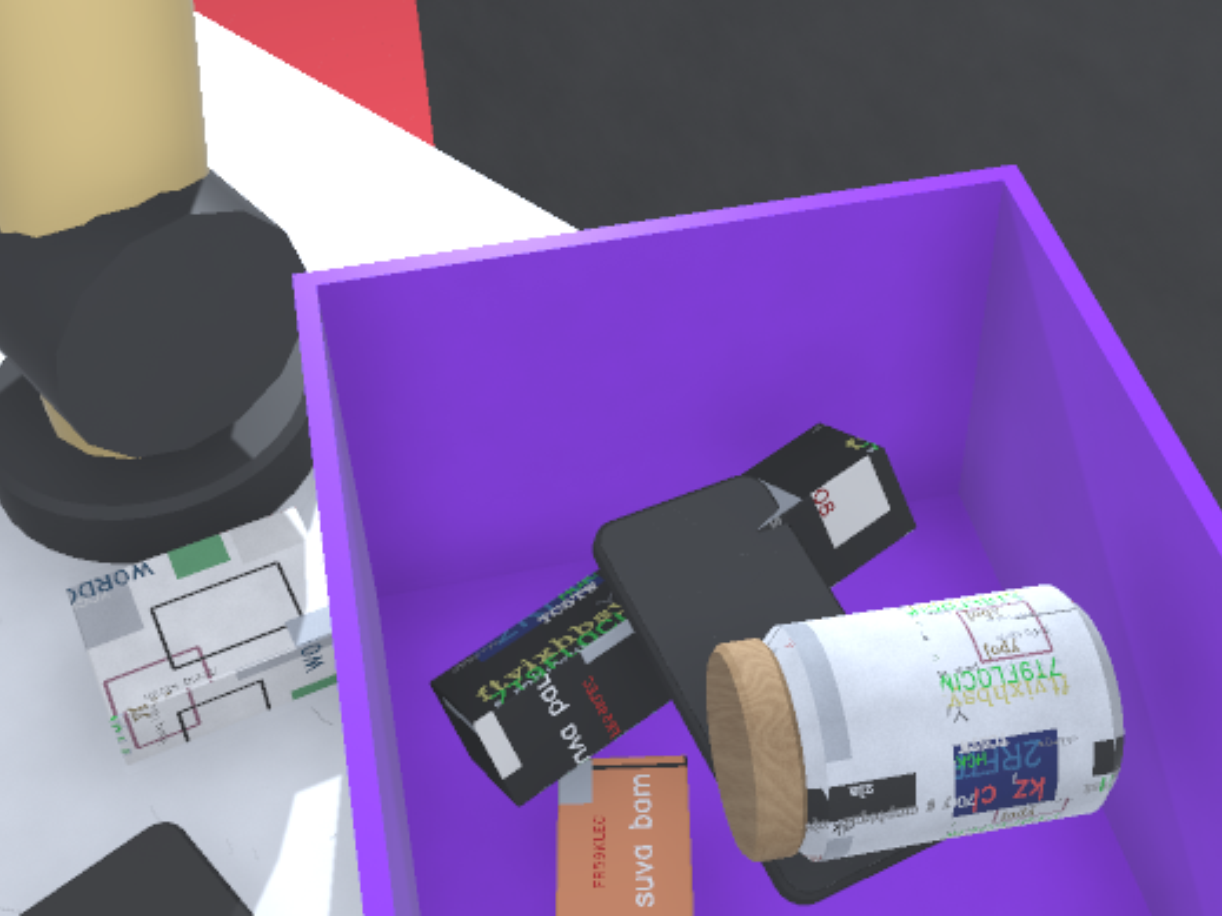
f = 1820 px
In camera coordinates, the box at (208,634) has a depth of 0.683 m.
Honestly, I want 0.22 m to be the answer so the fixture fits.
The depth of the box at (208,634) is 0.683 m.
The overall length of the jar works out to 0.122 m.
